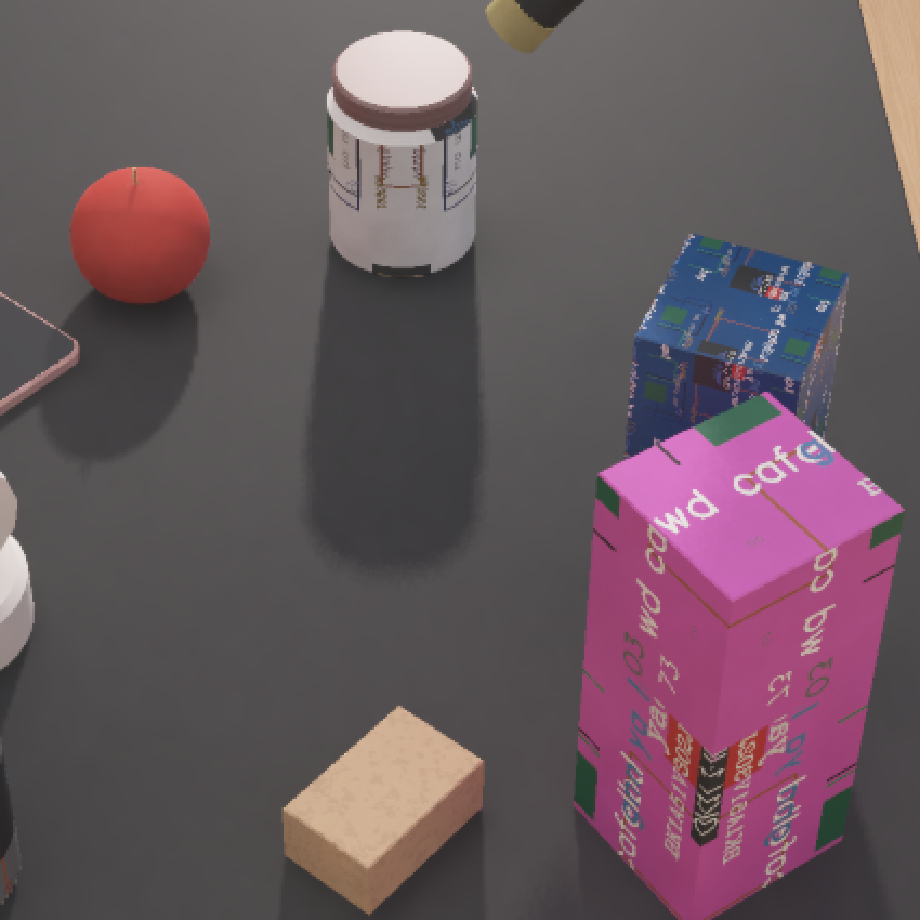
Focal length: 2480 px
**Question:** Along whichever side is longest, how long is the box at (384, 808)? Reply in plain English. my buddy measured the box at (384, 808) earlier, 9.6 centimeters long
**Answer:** The stated value is 9.6 centimeters.

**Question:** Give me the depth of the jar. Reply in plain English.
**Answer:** It's 151.2 centimeters away.

